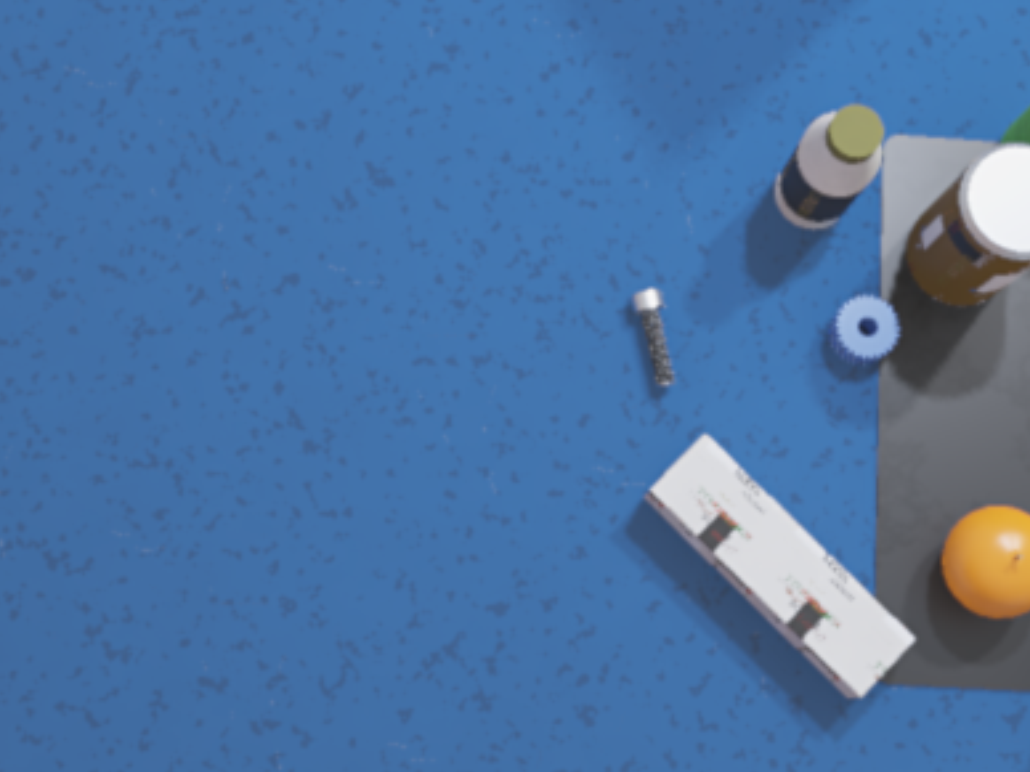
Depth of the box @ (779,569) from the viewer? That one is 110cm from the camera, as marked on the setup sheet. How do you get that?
Distance from the camera = 110.0 cm, as given
No estimate is needed, so the answer is 110.0 cm.
